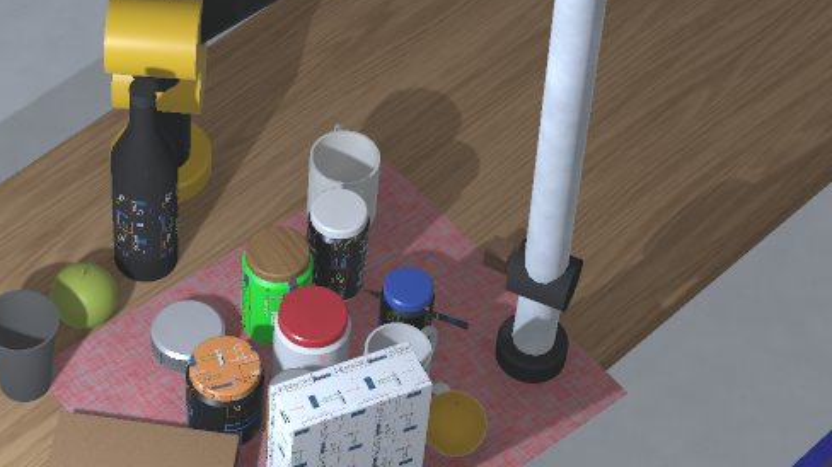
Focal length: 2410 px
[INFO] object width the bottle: 0.07 m.
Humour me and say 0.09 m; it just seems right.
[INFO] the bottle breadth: 0.07 m.
